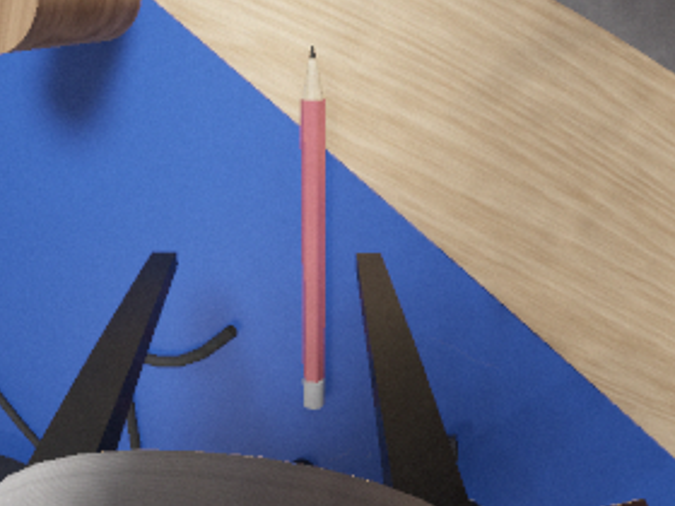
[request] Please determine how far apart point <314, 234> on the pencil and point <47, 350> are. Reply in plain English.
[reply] roughly 15.9 centimeters
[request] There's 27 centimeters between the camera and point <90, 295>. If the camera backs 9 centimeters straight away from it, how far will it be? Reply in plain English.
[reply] That would be 36 centimeters.
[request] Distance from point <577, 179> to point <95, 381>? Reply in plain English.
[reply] Straight line: 18 centimeters.
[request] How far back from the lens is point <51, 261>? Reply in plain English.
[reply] 26.7 centimeters from the camera.
